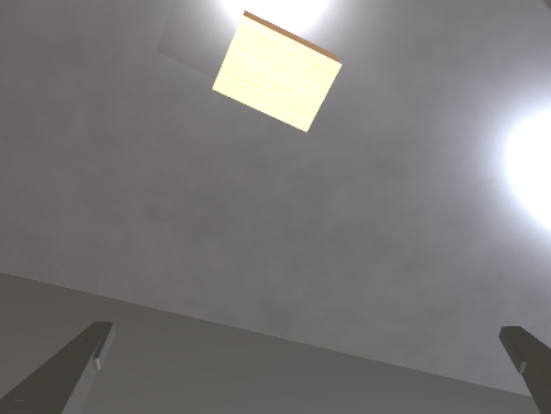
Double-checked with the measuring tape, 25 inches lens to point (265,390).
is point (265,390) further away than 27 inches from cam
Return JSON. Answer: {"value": false}
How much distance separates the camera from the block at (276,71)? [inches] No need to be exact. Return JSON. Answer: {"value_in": 12}
